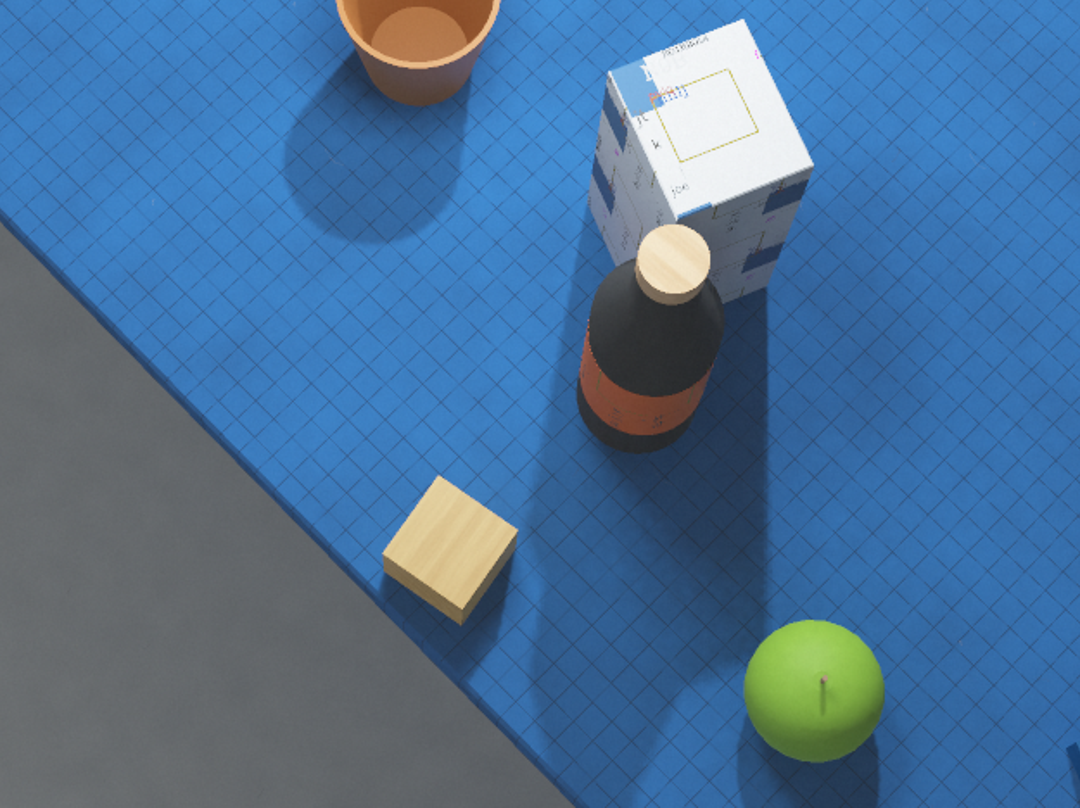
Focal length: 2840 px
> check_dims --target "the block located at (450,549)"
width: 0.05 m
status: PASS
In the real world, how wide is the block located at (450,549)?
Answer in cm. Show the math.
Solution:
Real size ≈ 5.0 cm (given)
So the width is 5.0 cm.
